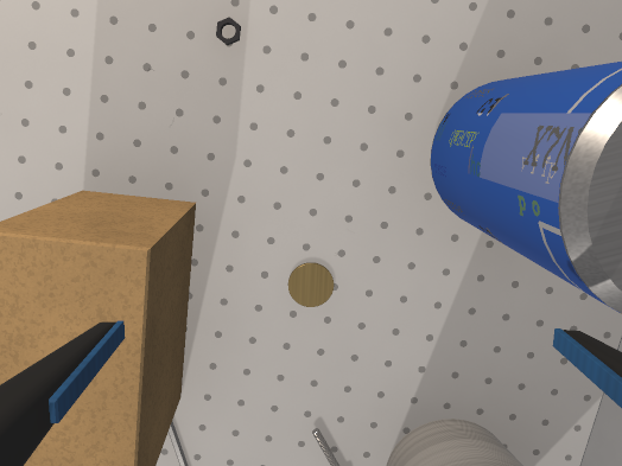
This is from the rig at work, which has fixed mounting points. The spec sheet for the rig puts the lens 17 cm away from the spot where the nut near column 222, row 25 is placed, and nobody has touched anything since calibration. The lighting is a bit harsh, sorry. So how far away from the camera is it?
It's 17 cm.
